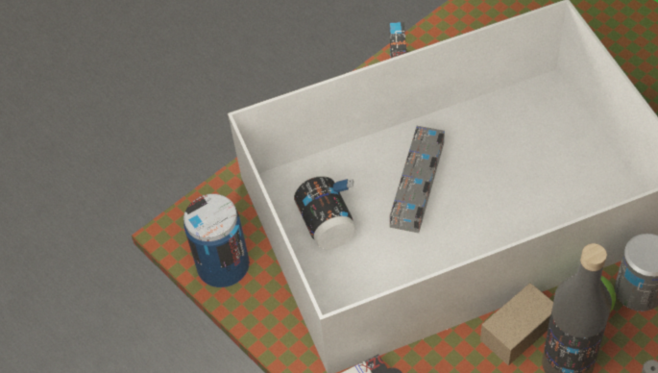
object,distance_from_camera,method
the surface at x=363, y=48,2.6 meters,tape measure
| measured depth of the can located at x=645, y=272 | 1.3 meters. |
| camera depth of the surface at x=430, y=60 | 1.4 meters. |
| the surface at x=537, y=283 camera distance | 1.3 meters. |
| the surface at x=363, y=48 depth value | 2.6 meters. |
